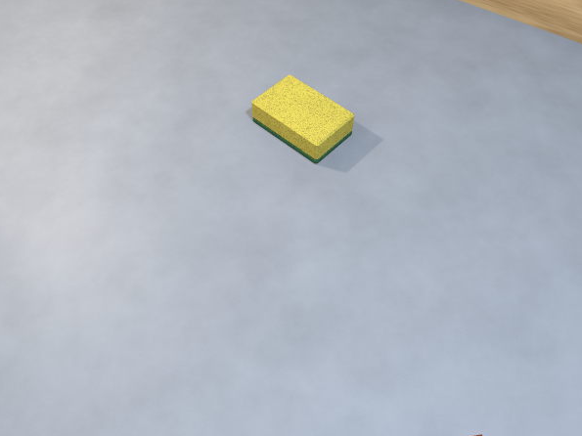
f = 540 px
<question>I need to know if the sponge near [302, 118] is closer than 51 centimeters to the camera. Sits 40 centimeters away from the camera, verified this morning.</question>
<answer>Yes.</answer>
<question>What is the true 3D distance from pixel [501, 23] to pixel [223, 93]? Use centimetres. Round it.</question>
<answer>~27 centimeters.</answer>
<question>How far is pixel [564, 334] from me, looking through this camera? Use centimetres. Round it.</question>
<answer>~33 centimeters.</answer>
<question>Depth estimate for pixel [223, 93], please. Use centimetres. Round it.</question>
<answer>~45 centimeters.</answer>
